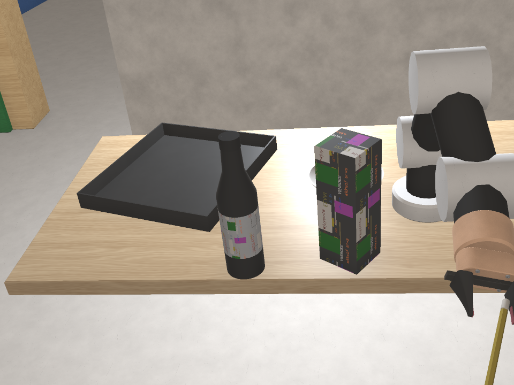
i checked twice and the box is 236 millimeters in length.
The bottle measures 64 millimeters across.
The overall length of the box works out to 236 millimeters.
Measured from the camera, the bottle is 984 millimeters away.
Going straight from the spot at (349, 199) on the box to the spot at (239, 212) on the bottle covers 173 millimeters.
